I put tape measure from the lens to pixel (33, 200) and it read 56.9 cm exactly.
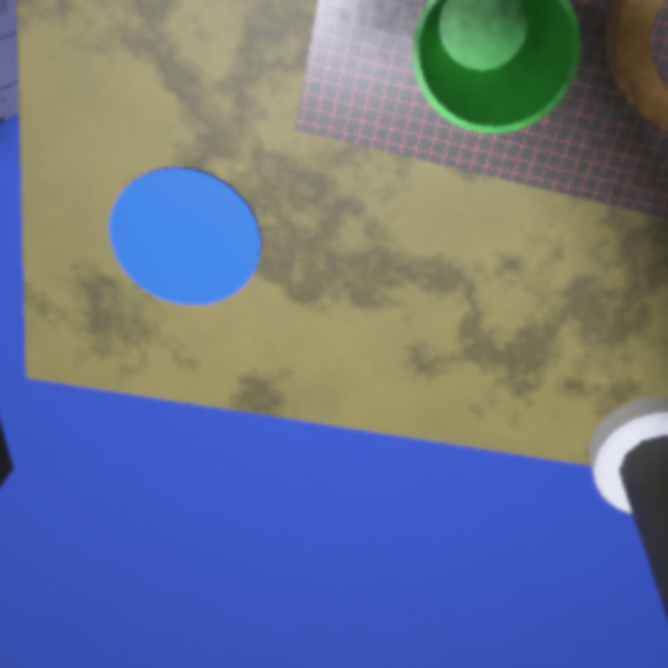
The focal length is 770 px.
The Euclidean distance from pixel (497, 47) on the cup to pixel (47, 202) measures 33.3 cm.
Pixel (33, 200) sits 56.9 cm from the camera.
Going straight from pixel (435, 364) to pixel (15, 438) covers 164.6 cm.
